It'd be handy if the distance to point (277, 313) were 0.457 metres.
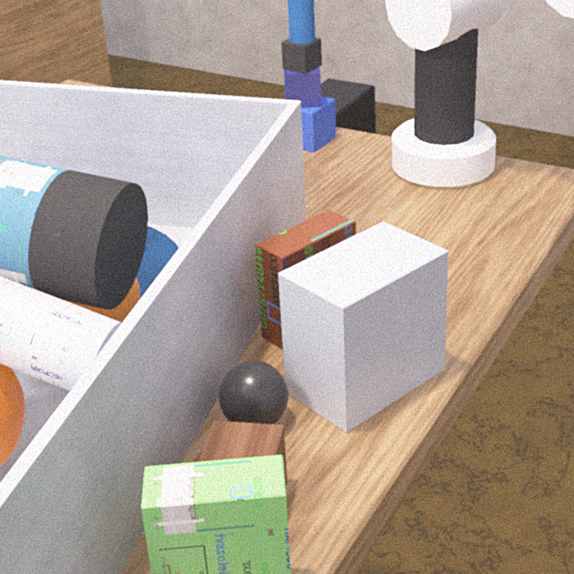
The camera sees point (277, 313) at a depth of 0.707 metres.
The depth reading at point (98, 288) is 0.594 metres.
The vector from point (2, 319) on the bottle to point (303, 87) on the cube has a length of 0.487 metres.
